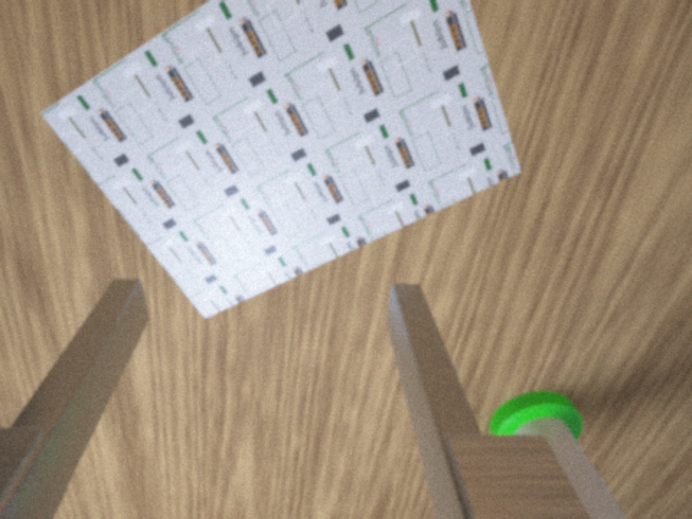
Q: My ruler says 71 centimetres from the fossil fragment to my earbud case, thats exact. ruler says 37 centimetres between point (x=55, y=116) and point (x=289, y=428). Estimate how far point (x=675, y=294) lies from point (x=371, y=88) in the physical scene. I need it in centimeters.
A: Straight line: 34 centimetres.
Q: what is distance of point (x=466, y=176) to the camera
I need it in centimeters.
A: That's 35 centimetres.
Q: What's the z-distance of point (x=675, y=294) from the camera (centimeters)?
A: The depth is 42 centimetres.
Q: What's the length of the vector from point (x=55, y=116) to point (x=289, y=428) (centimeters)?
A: 37 centimetres, going by the figure you gave.
